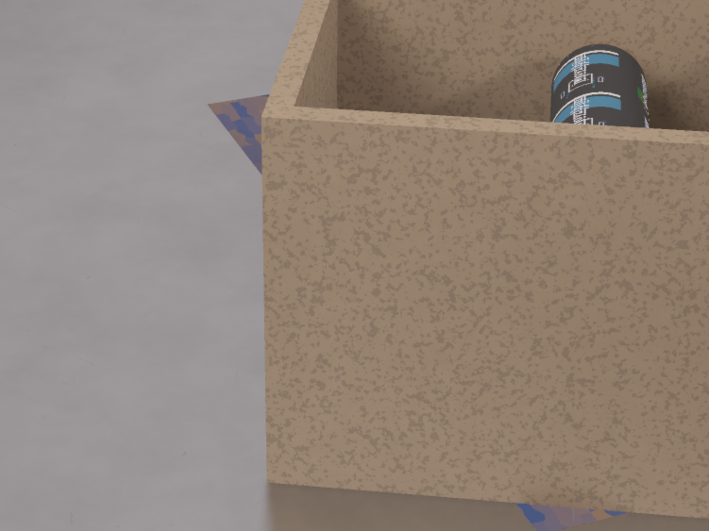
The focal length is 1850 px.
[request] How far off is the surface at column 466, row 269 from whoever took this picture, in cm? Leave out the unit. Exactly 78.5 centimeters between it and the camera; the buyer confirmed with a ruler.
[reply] 78.5
